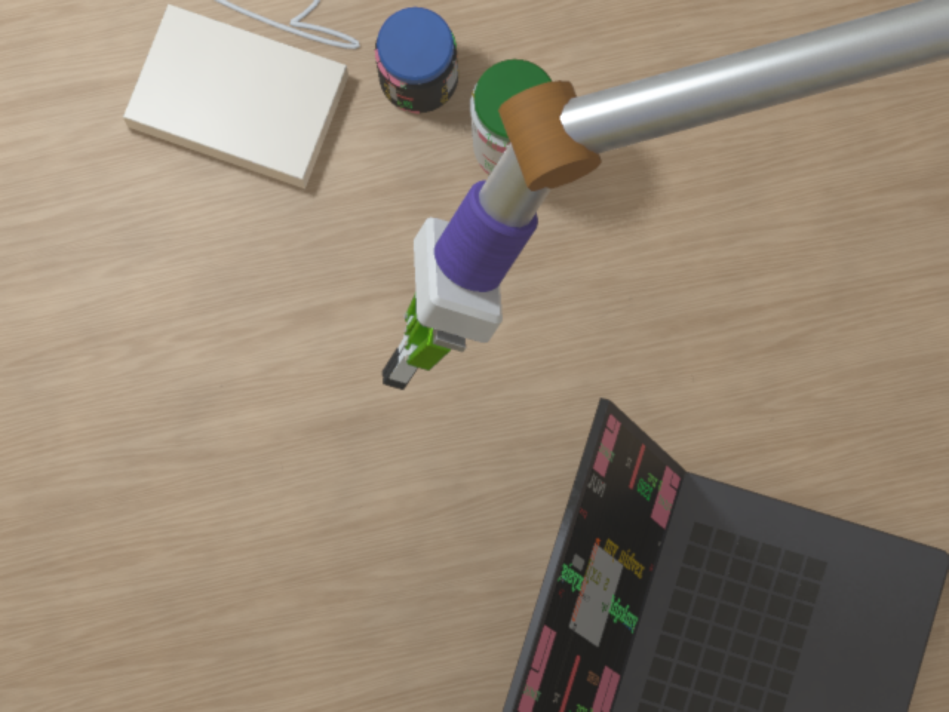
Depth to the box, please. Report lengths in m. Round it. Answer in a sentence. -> Measured from the camera, the box is 2.5m away.
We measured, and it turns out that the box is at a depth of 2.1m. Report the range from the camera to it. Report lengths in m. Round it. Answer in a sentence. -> The depth of the box is 2.1m.
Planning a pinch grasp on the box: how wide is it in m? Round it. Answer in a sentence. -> For the box, the width is 0.1m.
